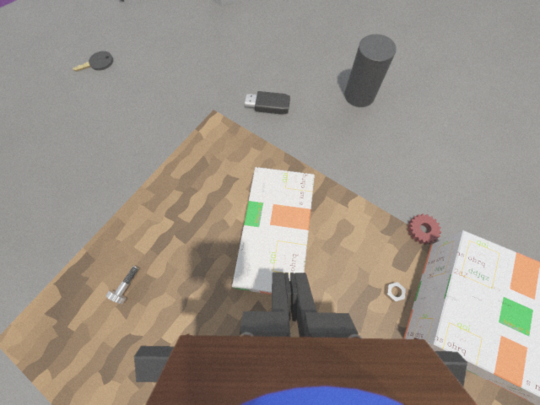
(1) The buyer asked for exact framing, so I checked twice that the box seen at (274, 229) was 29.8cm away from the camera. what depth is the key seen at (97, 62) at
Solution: about 42.6cm
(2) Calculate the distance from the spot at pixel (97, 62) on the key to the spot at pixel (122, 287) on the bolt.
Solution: about 34.4cm
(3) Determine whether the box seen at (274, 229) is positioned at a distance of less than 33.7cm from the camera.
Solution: yes
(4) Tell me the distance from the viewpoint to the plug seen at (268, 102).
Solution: about 38cm
